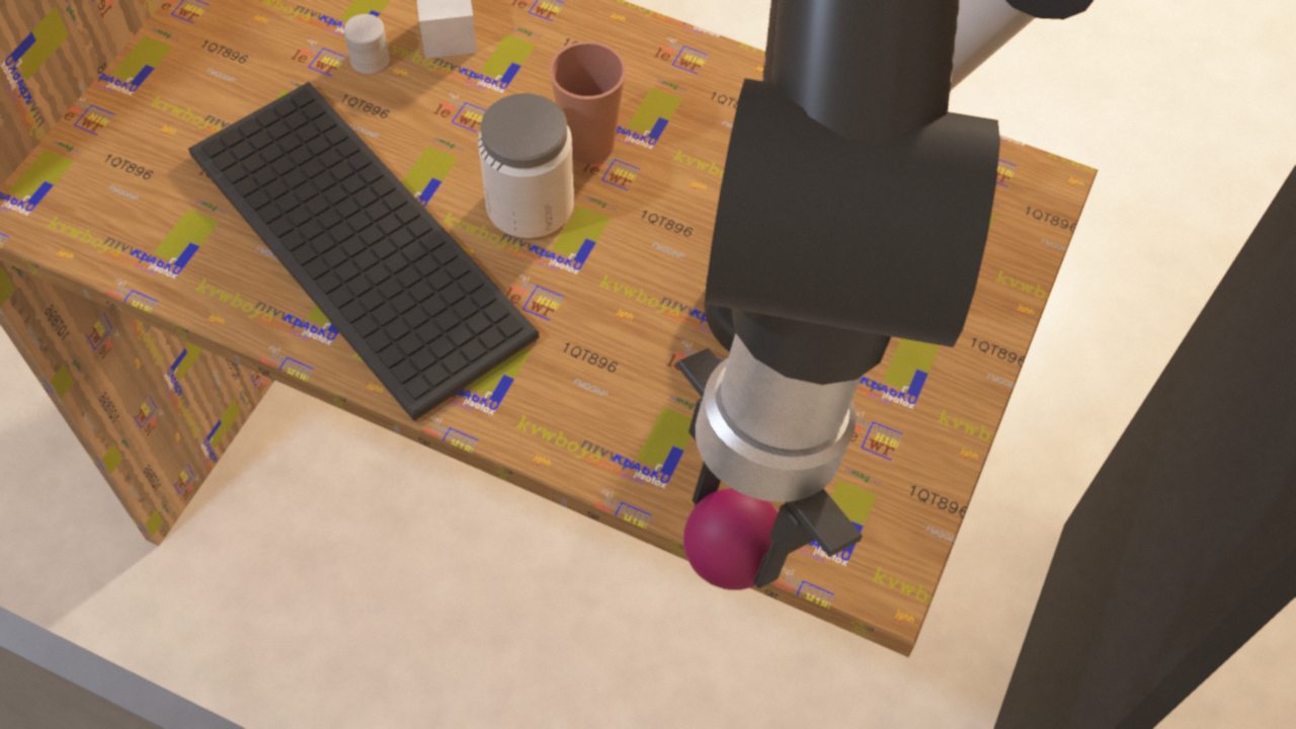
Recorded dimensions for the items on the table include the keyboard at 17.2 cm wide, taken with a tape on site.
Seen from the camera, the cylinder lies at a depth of 176.5 cm.
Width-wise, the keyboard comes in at 17.2 cm.
